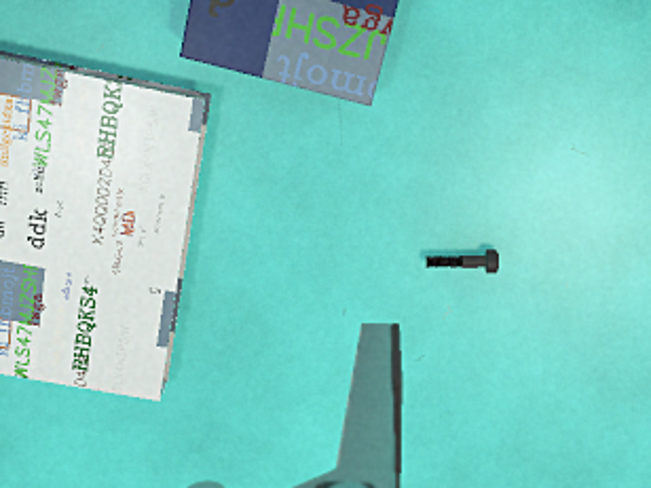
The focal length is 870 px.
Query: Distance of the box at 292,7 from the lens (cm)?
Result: 29.7 cm
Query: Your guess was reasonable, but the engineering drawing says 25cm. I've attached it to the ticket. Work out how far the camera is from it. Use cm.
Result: 25 cm
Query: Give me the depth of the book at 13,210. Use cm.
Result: 28 cm
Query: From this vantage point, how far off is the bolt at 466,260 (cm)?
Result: 28.9 cm
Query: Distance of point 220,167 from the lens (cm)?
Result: 28.8 cm
